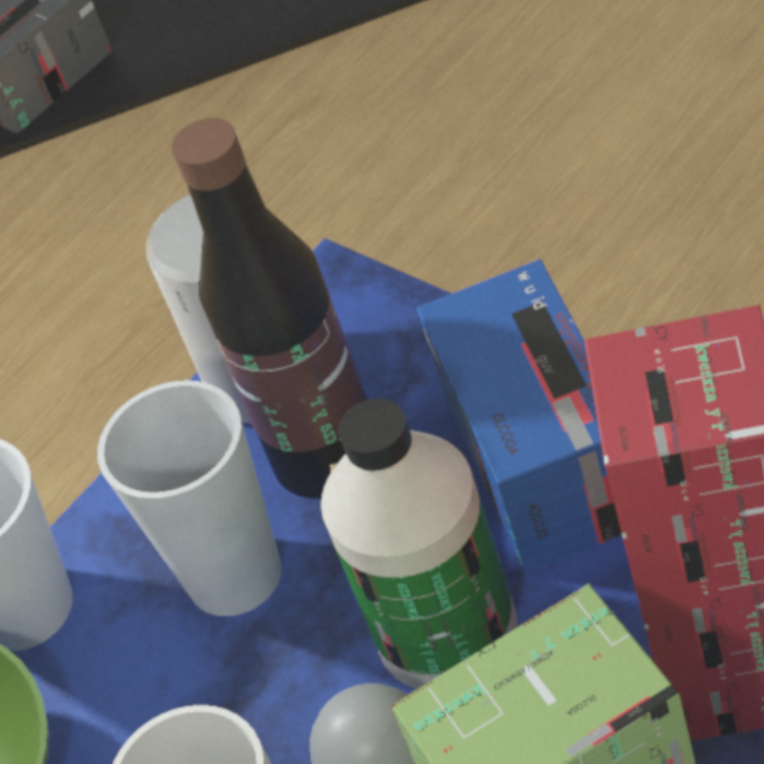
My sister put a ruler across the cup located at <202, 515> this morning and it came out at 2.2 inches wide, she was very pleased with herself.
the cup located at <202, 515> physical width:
2.2 inches
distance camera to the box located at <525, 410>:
37 inches
